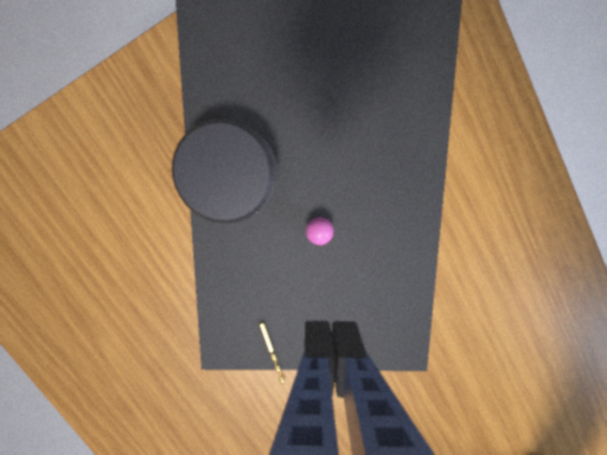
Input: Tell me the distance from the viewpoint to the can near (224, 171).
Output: Approx. 0.247 m
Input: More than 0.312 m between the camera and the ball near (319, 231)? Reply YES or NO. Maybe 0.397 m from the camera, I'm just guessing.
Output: NO
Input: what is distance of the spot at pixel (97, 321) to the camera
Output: Approx. 0.314 m
